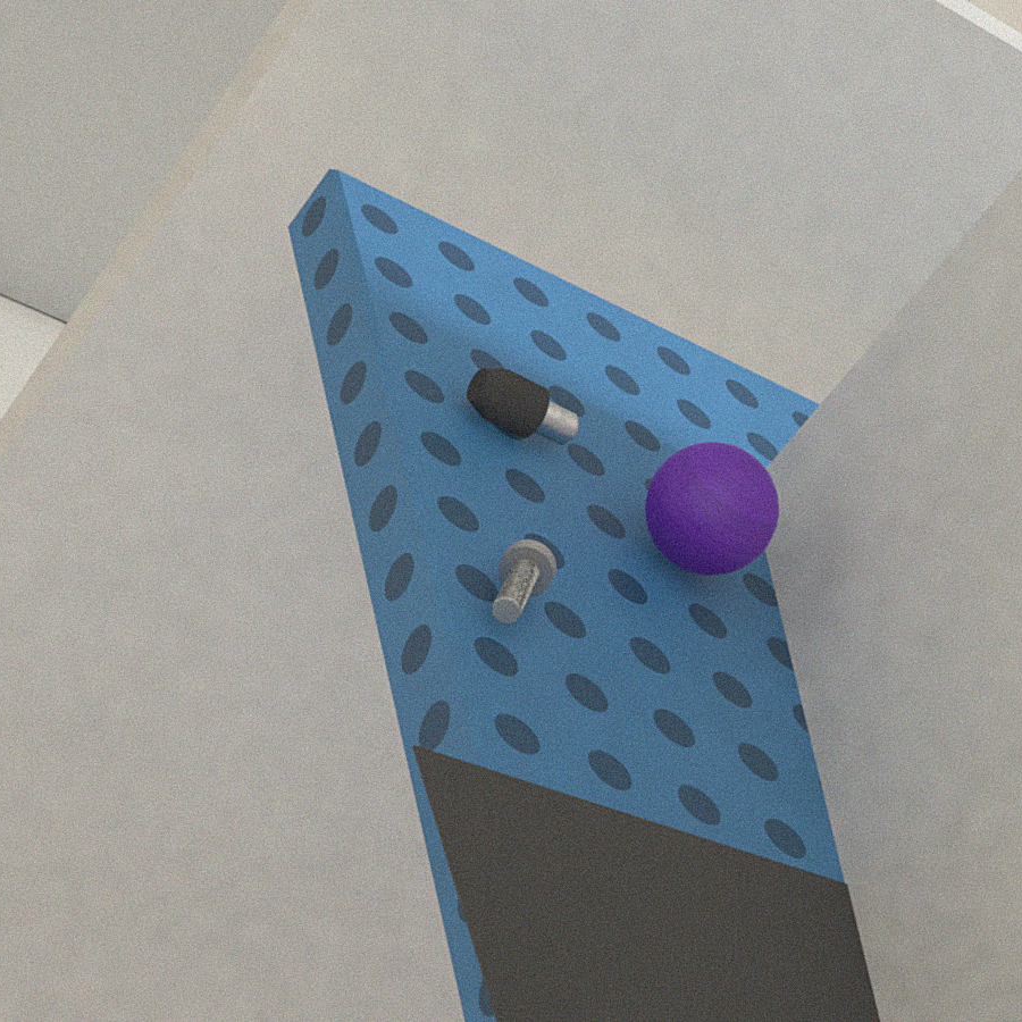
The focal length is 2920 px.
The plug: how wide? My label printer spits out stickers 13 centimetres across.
1.6 centimetres

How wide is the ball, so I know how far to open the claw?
3.9 centimetres

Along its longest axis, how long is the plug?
3.6 centimetres

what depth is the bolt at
78.6 centimetres

